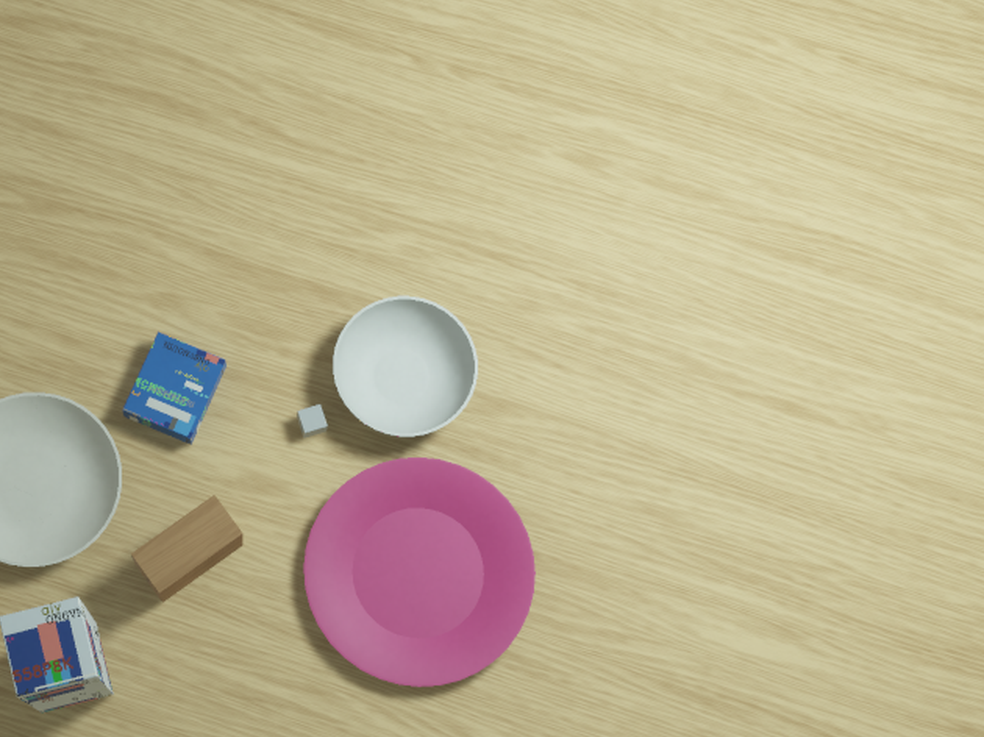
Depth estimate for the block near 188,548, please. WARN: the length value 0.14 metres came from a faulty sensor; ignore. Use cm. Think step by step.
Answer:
True span ≈ 9.5 cm
Opposite edges: (145, 579), (230, 518)
Span in pixels = √((230 − 145)² + (579 − 518)²) = 105 px
Focal length ≈ 1750 px
Depth = focal length × true span / span in pixels = 1750 × 9.5 / 105 = 158.3 cm
